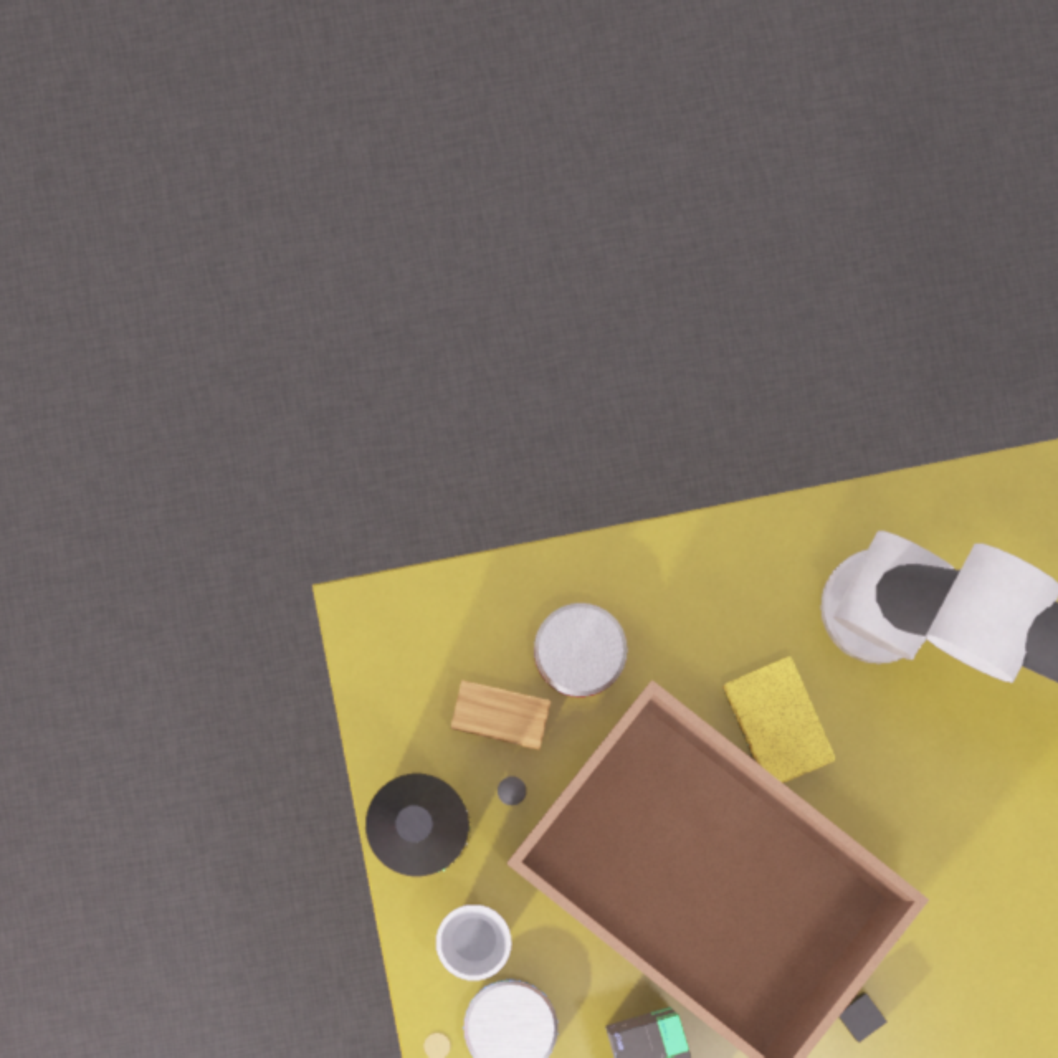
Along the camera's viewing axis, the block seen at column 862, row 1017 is 9.6 feet out.
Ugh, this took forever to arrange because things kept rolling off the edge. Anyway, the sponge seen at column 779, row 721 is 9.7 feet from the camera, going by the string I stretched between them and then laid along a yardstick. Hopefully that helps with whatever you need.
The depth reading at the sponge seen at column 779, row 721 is 9.7 feet.
